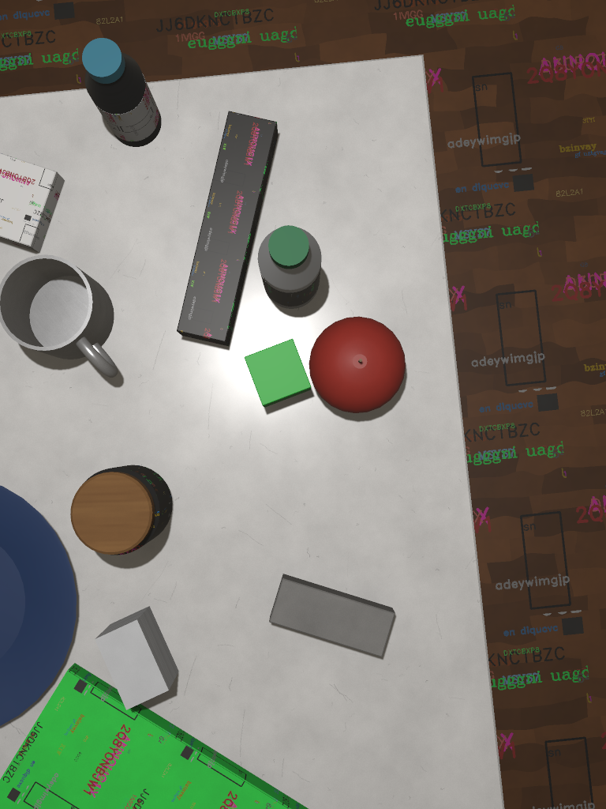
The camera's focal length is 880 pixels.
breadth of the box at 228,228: 46 mm
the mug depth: 794 mm
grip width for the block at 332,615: 42 mm
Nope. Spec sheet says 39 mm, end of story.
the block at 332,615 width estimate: 39 mm
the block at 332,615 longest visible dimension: 94 mm
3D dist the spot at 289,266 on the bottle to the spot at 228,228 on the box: 124 mm
